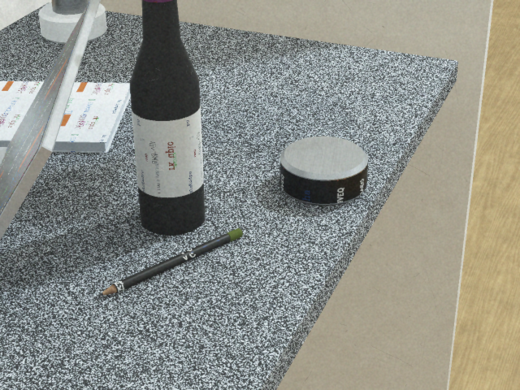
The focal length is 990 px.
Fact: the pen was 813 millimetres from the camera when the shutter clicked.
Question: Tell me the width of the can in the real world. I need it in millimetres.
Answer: 80 millimetres

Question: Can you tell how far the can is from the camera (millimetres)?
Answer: 888 millimetres

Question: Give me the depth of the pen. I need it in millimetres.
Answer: 813 millimetres

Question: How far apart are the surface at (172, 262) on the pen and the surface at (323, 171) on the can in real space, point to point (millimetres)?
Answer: 168 millimetres

